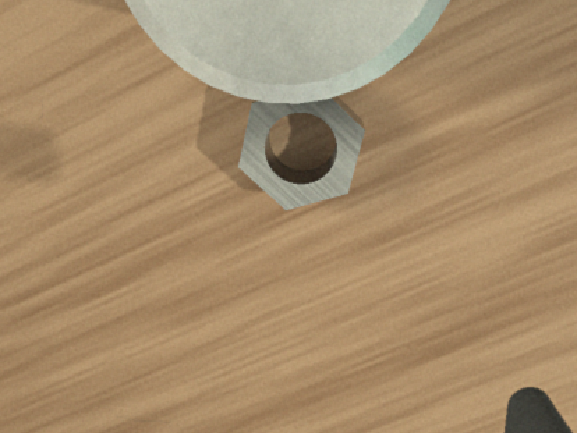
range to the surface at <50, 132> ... 10.3 in.
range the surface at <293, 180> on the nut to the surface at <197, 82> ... 2 in.
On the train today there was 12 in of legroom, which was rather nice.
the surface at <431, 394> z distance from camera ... 11.3 in.
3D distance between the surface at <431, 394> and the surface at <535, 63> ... 5.3 in.
